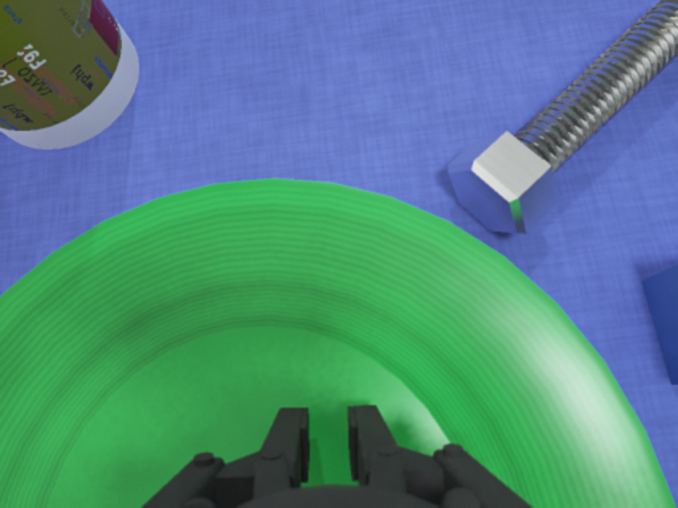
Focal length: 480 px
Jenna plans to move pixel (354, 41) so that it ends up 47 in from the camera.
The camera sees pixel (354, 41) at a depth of 8.2 in.
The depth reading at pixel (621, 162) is 7.1 in.
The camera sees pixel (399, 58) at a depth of 8 in.
